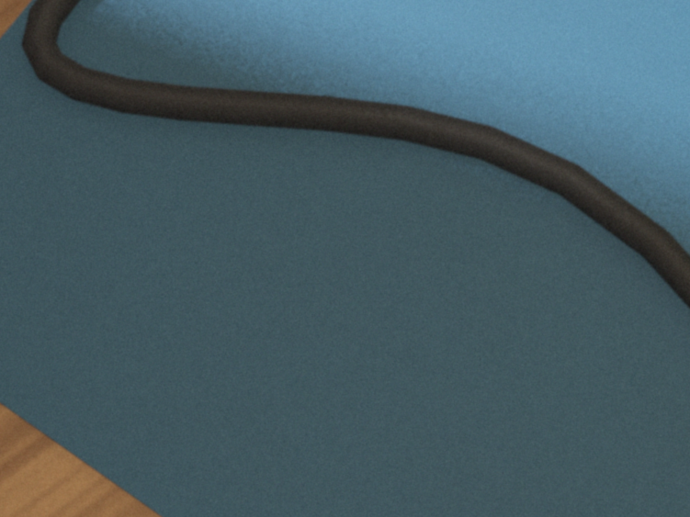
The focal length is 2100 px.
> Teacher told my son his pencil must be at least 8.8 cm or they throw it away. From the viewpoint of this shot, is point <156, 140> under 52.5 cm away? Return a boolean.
True
